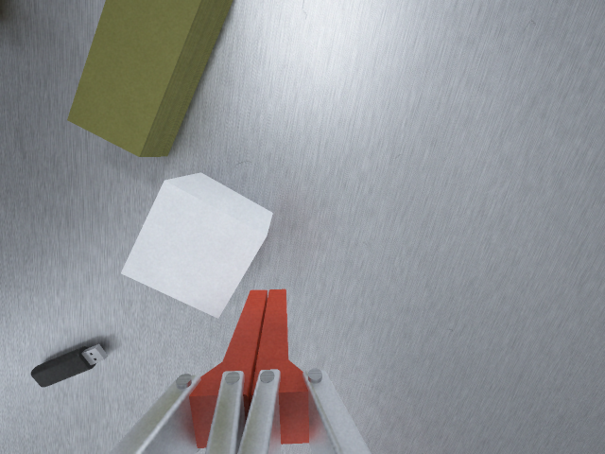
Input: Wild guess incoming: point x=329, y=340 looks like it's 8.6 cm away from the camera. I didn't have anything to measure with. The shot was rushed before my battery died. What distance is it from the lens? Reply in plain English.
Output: About 21.5 cm from the camera.
